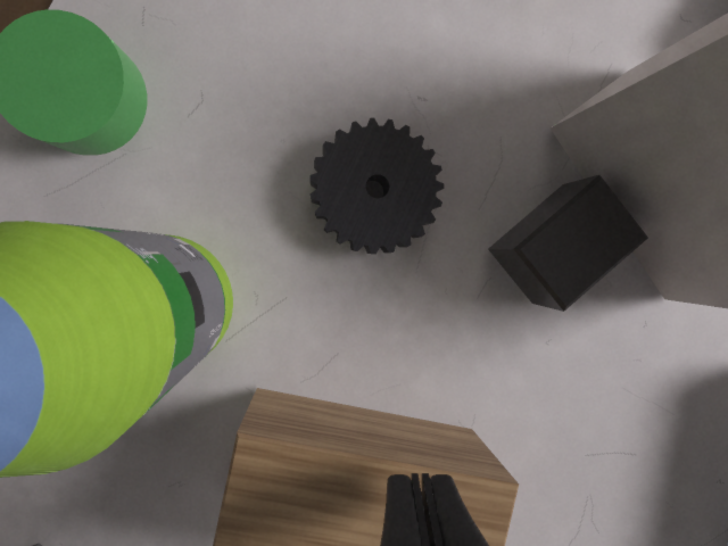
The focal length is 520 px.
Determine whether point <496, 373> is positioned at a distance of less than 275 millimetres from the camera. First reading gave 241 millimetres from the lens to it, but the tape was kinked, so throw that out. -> Yes.
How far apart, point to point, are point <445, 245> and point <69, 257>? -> 122 millimetres.
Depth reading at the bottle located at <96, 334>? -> 80 millimetres.
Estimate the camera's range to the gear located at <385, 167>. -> 161 millimetres.
